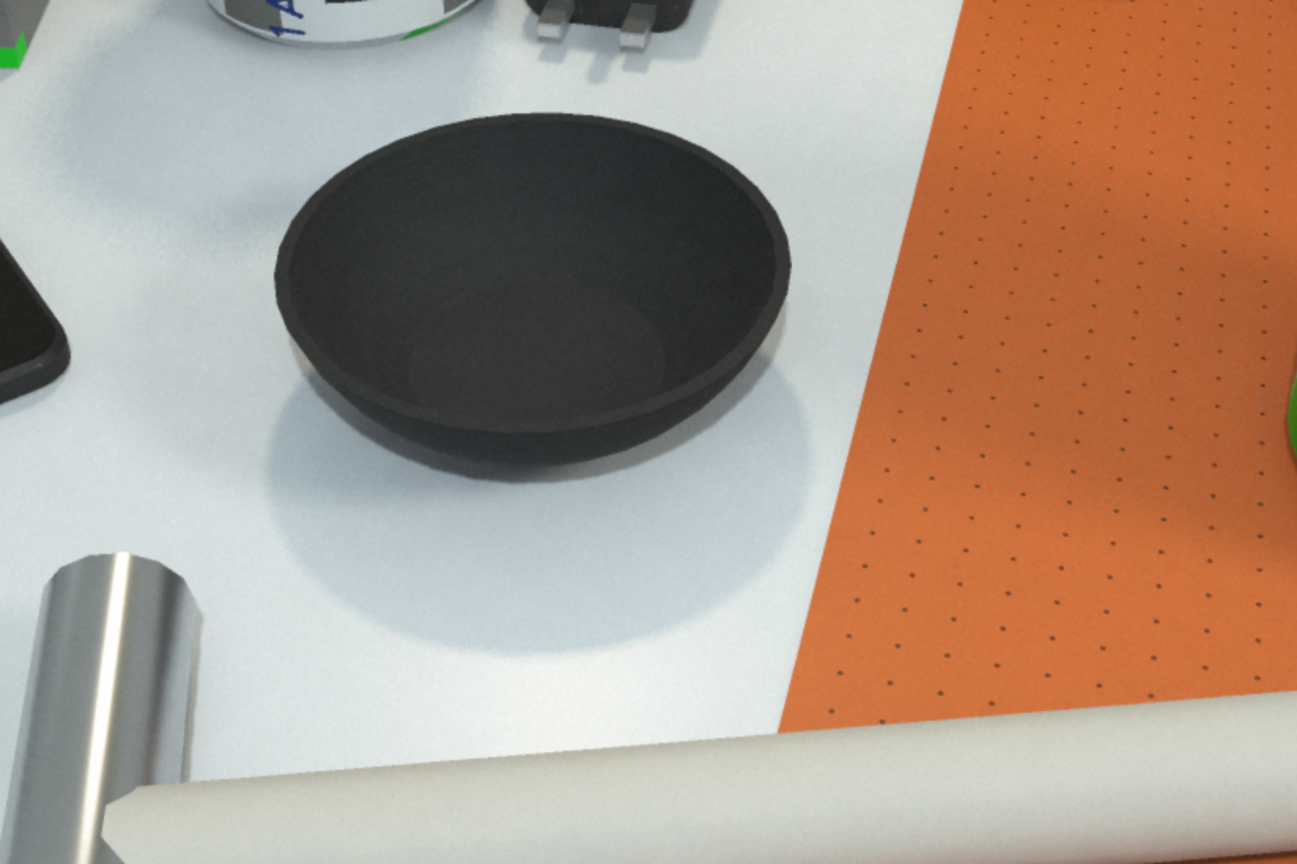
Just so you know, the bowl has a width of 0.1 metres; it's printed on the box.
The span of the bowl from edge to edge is 0.1 metres.
